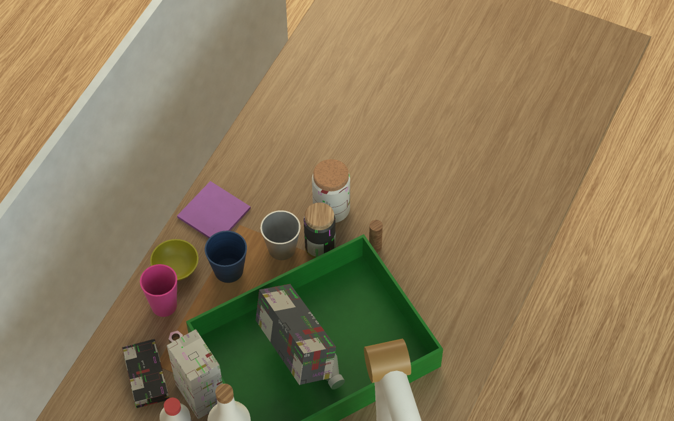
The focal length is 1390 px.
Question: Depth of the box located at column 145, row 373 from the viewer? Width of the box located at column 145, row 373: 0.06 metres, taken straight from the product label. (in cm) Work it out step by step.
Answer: Real size = 6.0 cm (from the question)
Endpoints: (129, 377), (161, 369)
Size in the image = √((161 - 129)² + (377 - 369)²) = 33 px
Depth = focal length · real size / size in the image = 1390 · 6.0 / 33 = 252.7 cm
